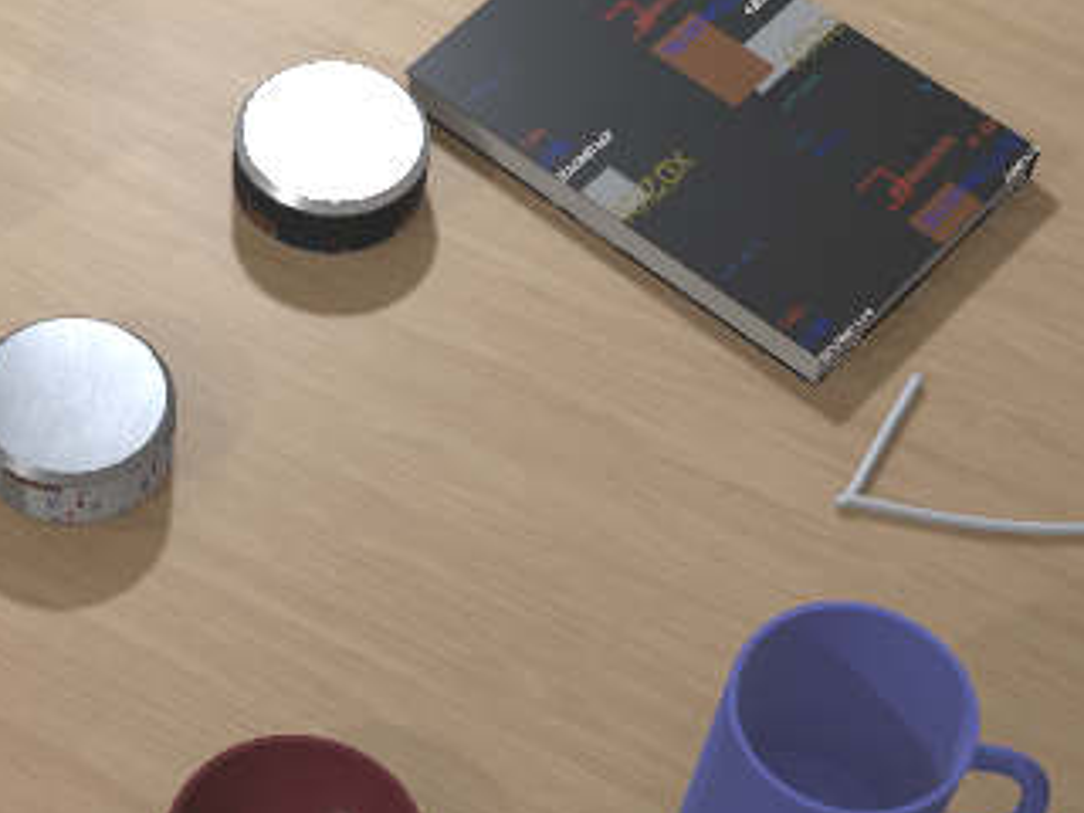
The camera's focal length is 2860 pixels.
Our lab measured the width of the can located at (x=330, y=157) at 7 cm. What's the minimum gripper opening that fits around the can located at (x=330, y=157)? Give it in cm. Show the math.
Physical size = 7.0 cm (from the question)
There's nothing to calculate: the width is 7.0 cm.
